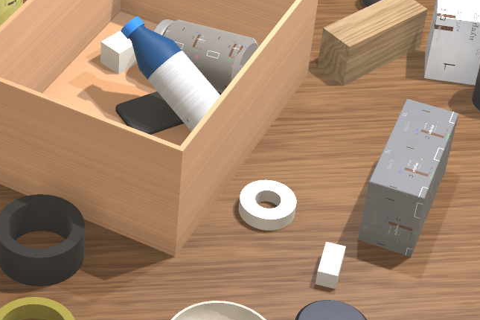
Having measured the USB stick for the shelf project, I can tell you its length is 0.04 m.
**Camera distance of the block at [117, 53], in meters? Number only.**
1.91

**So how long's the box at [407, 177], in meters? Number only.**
0.19

